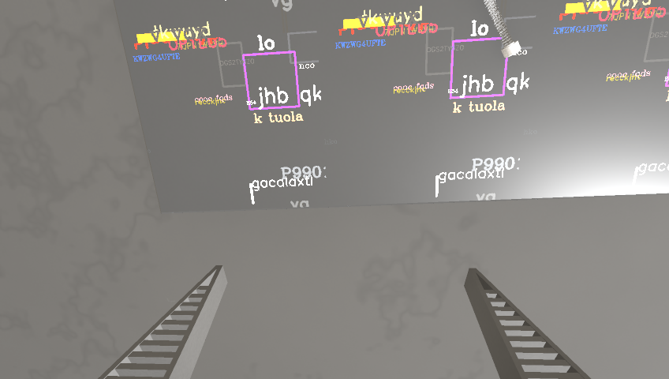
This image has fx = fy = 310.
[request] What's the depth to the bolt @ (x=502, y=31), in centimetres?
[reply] 9.1 centimetres
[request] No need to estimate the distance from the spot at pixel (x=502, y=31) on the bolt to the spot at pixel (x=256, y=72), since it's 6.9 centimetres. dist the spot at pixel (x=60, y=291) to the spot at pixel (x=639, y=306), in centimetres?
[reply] 26.1 centimetres
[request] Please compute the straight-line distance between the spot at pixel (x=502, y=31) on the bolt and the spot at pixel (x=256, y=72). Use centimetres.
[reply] 6.9 centimetres
